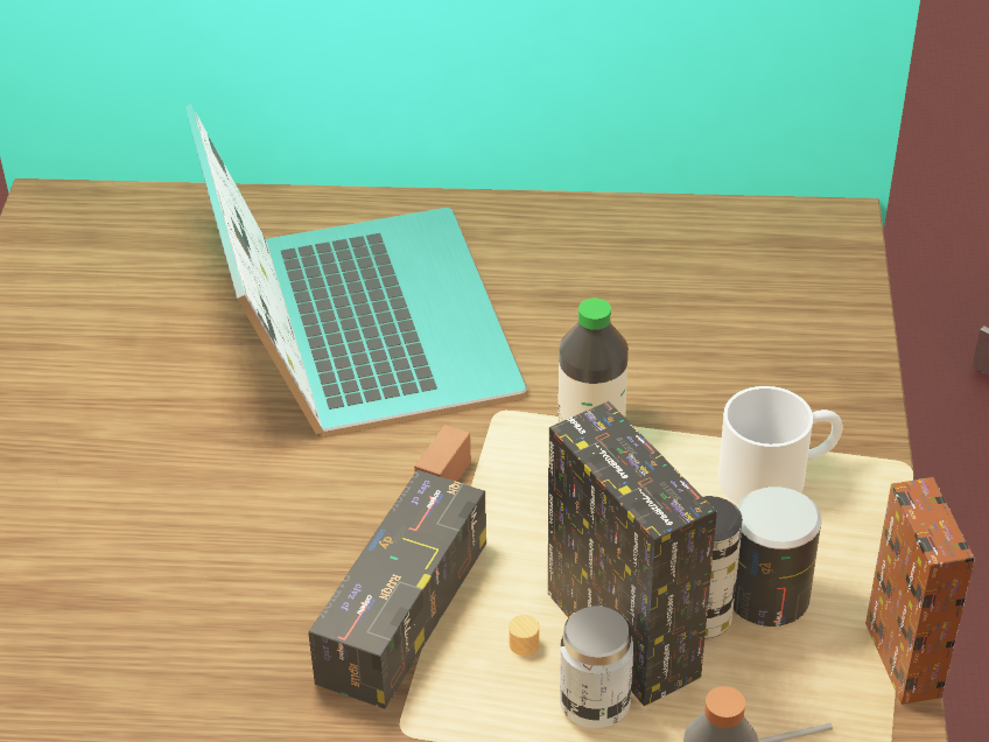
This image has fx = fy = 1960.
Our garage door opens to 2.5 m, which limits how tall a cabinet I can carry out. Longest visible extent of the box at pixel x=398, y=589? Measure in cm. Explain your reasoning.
Depth ≈ 173.2 cm
Opposite edges: (334, 690), (461, 483)
Apparent size = √((461 - 334)² + (690 - 483)²) = 243 px
Actual size = depth × apparent size / focal length = 173.2 × 243 / 1960 = 21.5 cm
